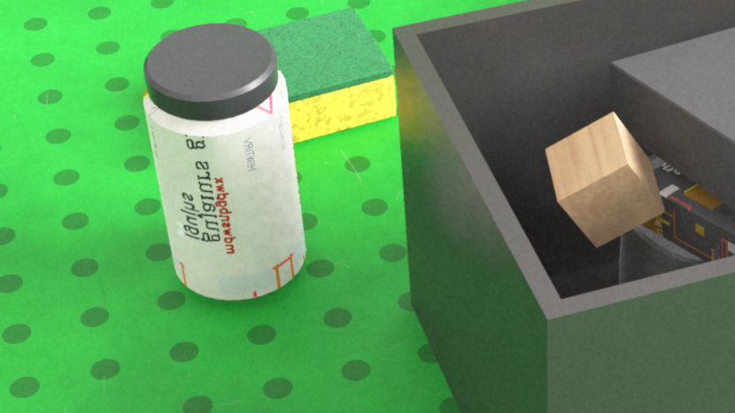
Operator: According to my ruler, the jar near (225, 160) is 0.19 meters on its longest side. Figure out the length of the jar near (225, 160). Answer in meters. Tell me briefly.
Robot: 0.19 meters.
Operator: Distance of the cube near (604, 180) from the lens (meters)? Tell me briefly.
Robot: 1.008 meters.
